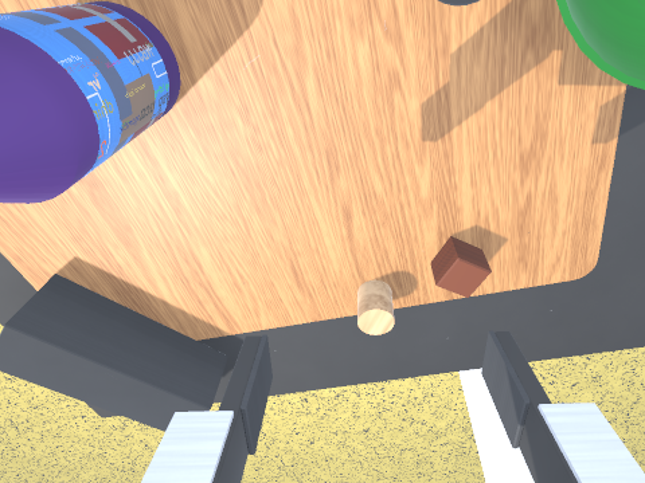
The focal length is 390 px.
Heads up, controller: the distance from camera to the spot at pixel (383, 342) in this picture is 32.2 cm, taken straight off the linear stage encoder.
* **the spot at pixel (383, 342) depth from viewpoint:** 32.2 cm
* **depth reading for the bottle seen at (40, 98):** 12.7 cm
